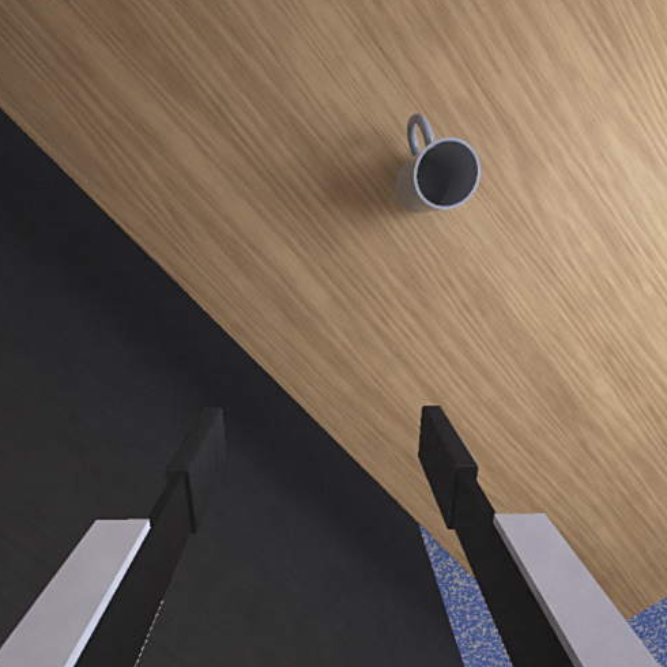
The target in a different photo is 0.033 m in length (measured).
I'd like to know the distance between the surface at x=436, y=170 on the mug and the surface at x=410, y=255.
around 0.105 m
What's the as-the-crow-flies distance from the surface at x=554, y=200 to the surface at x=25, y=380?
around 0.683 m
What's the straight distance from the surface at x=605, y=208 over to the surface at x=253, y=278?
around 0.461 m
